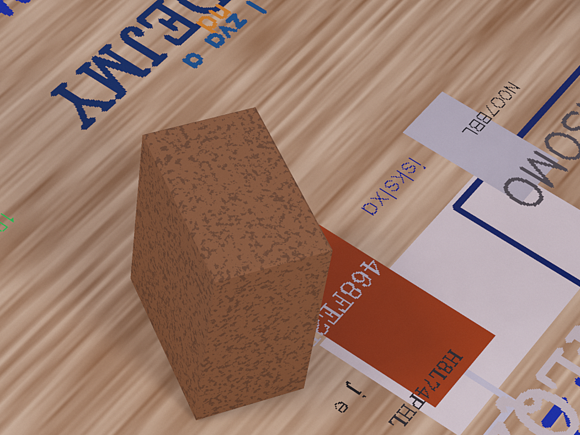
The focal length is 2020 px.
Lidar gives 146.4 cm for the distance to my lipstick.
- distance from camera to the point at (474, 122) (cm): 81.1
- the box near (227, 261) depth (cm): 64.9
